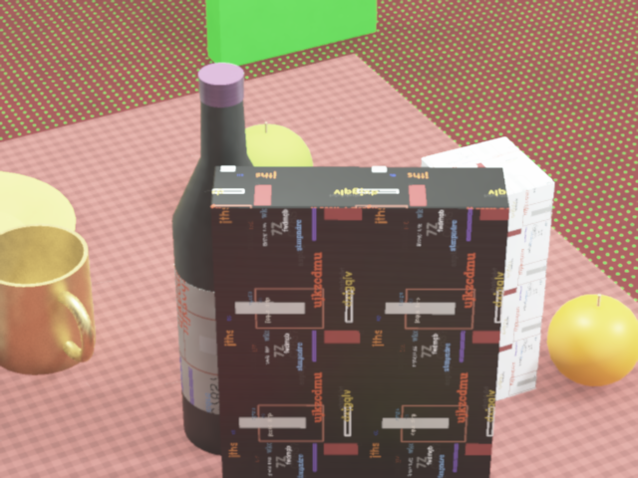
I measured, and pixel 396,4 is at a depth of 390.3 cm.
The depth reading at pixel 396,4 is 390.3 cm.
